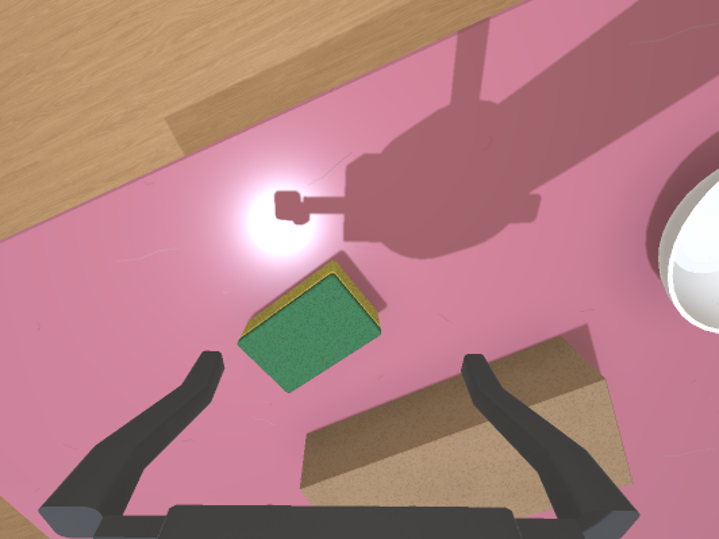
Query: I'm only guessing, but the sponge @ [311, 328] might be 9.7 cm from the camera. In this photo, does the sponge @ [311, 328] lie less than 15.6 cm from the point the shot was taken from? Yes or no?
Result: no
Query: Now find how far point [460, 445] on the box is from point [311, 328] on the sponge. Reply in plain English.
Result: Straight line: 14 cm.
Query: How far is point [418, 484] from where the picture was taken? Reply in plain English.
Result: 28 cm from the camera.
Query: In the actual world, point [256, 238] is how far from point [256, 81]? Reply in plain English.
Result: Close to 97.1 cm.
